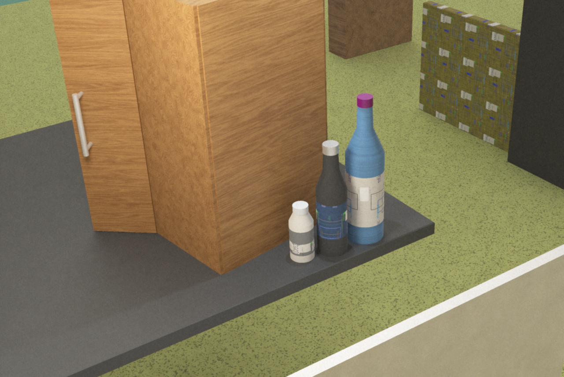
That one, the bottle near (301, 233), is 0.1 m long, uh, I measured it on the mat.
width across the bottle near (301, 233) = 0.04 m
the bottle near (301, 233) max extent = 0.1 m
